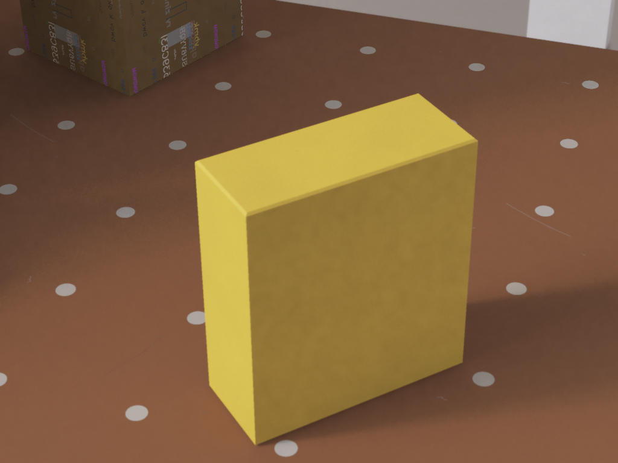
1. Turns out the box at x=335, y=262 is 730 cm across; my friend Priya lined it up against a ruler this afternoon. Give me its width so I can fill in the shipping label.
It looks closer to 9.1 cm, so I'd double-check that 730 cm.
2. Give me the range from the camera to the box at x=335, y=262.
about 44.4 cm
